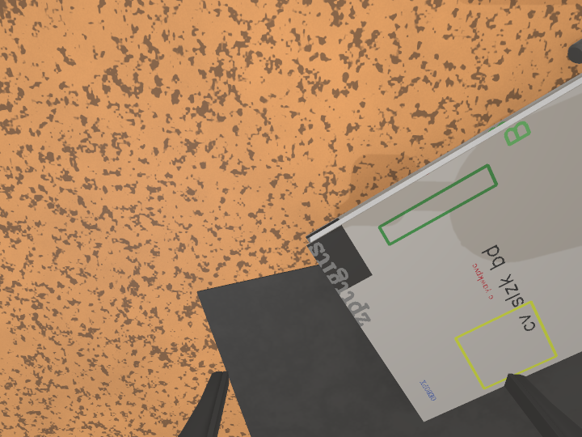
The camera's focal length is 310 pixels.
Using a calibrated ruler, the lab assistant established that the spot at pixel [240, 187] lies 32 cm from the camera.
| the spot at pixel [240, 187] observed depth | 32 cm |
